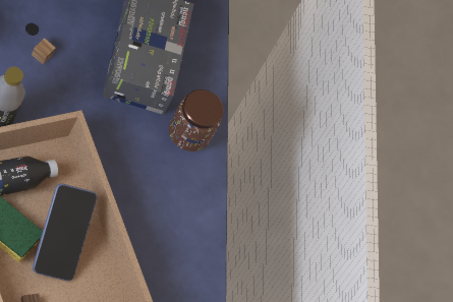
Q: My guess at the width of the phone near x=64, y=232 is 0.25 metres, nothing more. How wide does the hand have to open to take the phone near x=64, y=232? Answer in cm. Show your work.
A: Depth ≈ 455.5 cm
Endpoints: (44, 226), (85, 238)
Span in the image = √((85 − 44)² + (238 − 226)²) = 43 px
Focal length ≈ 2700 px
True span = depth × span in the image ÷ focal length = 455.5 × 43 ÷ 2700 = 7.3 cm
